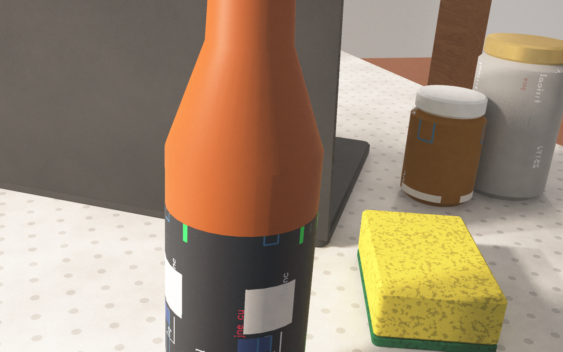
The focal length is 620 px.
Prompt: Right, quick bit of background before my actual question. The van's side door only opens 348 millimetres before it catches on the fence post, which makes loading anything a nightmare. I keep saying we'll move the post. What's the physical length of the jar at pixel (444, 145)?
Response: around 106 millimetres

